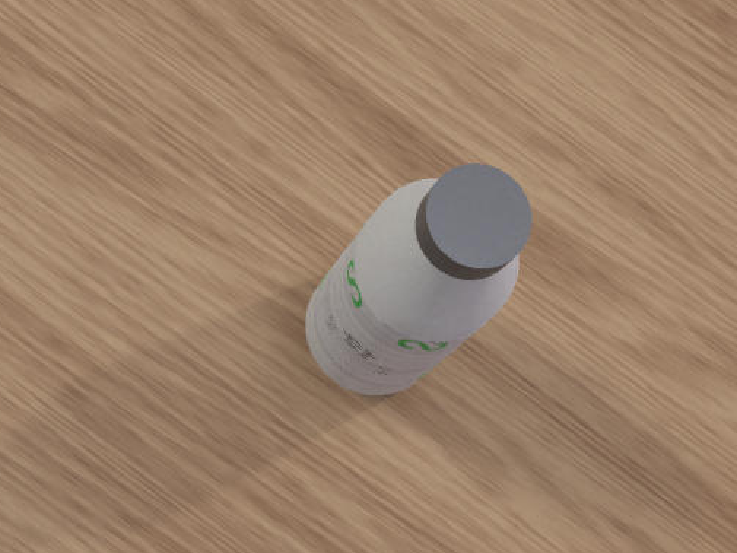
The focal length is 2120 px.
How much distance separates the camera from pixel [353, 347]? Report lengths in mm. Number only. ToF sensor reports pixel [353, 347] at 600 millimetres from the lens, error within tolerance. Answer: 600
